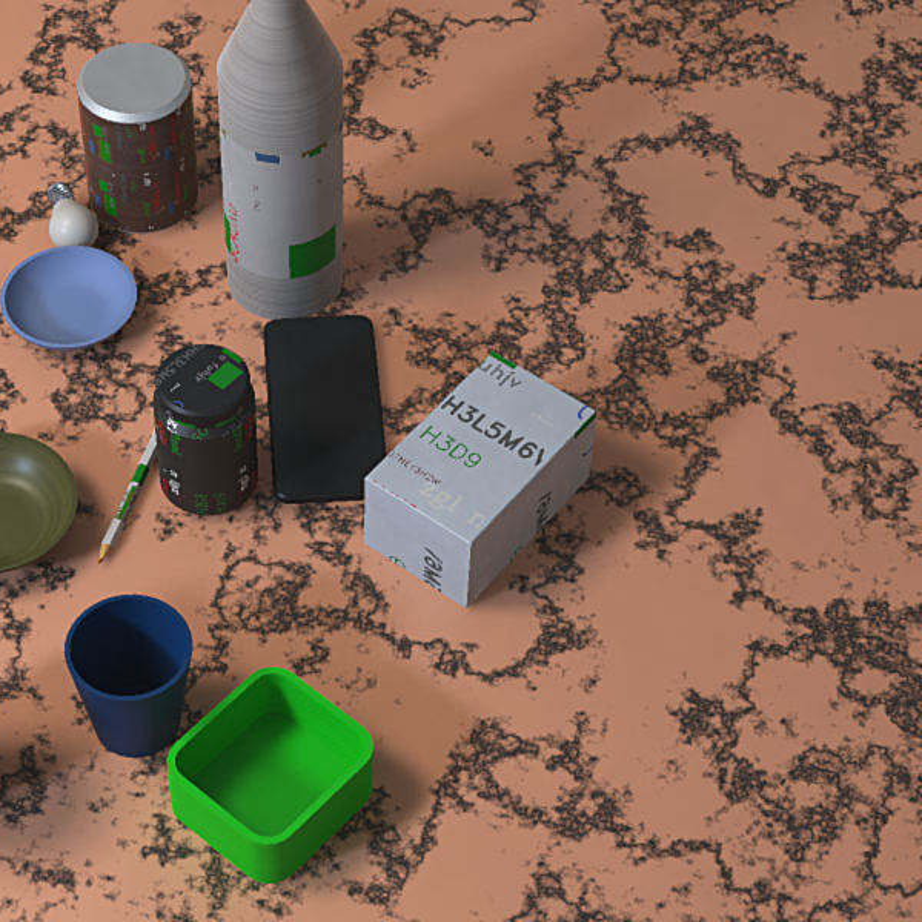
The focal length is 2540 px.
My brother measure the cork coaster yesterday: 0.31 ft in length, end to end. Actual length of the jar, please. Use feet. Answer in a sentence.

The longest visible dimension of the jar is 0.4 ft.

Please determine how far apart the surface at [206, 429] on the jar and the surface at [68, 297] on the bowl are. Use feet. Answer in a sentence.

Measured point to point, the surface at [206, 429] on the jar and the surface at [68, 297] on the bowl are 0.7 ft apart.

